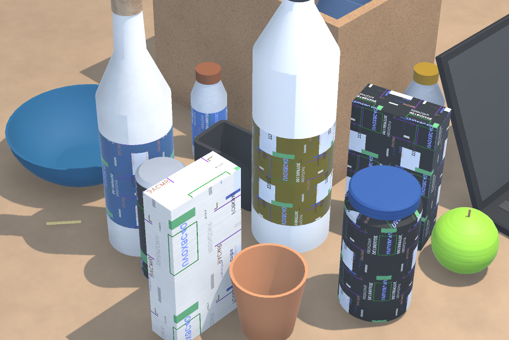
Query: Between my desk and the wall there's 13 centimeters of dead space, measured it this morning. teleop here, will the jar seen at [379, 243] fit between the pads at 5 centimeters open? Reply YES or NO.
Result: NO
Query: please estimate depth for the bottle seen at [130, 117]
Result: 101 centimeters
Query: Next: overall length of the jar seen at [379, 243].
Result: 16 centimeters
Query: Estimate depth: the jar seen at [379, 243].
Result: 98 centimeters
